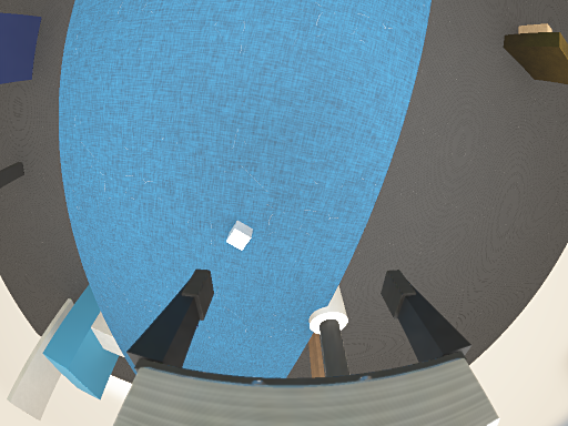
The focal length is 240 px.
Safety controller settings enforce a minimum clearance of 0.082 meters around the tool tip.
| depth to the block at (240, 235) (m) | 0.371 |
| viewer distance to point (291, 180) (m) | 0.363 |
